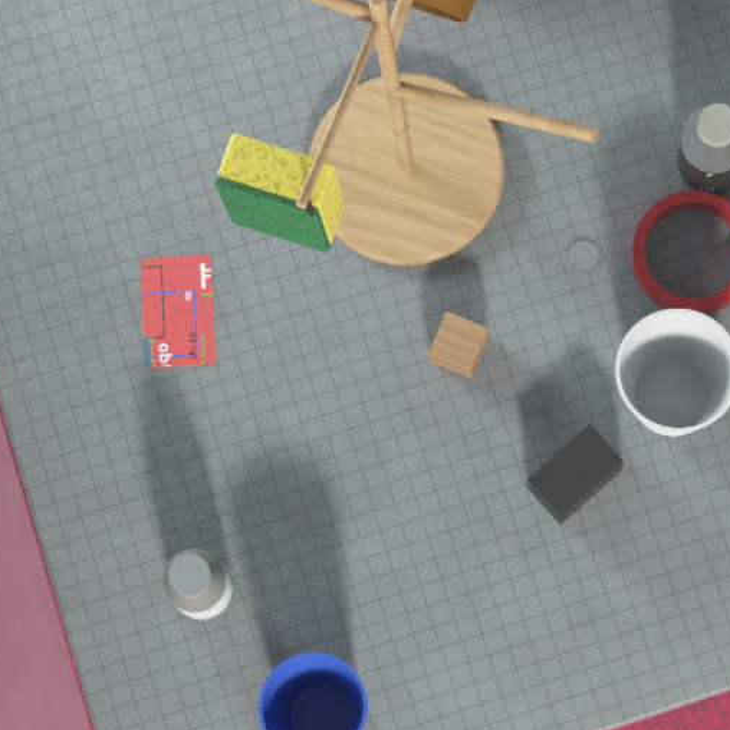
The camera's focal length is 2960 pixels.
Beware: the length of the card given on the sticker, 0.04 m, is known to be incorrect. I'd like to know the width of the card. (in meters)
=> 0.05 m
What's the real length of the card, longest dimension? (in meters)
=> 0.08 m
